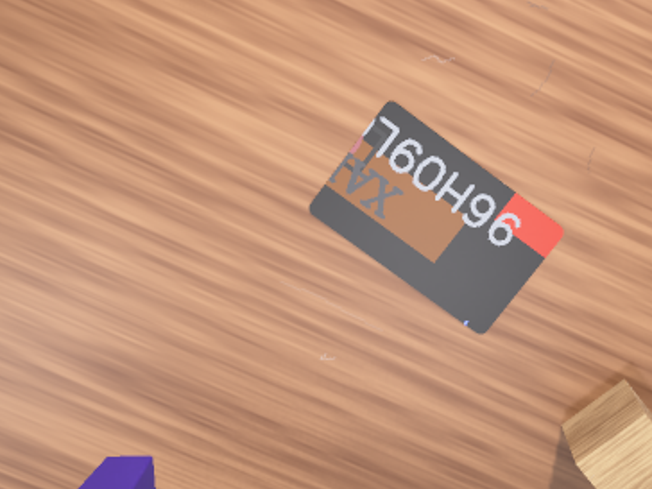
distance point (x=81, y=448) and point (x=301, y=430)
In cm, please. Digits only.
8.8

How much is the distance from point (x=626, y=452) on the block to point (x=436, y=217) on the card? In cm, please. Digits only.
11.2

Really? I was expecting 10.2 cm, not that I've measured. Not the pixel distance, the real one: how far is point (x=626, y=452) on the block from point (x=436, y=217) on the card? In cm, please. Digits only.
11.2

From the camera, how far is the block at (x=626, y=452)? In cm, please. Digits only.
33.4

